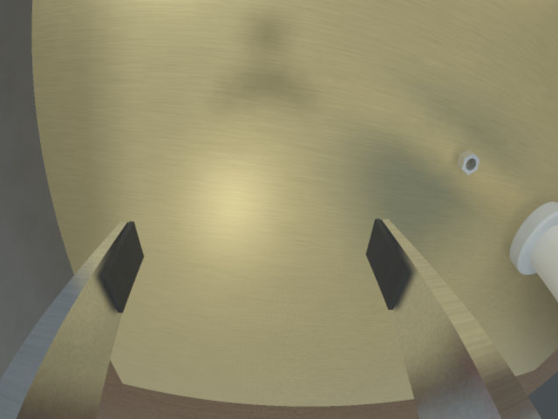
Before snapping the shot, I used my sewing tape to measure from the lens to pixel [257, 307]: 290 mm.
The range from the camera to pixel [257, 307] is 290 mm.
